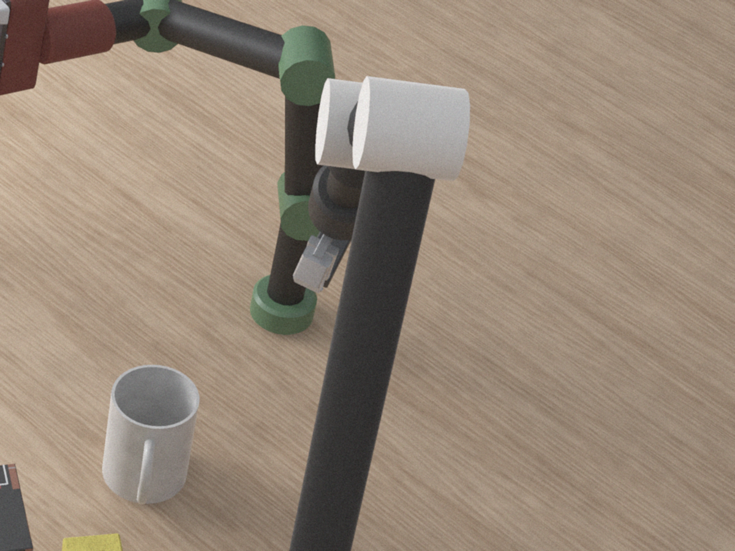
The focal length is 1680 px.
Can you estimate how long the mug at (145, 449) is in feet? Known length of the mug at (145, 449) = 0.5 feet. 0.5 feet
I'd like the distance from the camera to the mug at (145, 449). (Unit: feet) 5.8 feet
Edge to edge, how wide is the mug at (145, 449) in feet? 0.3 feet
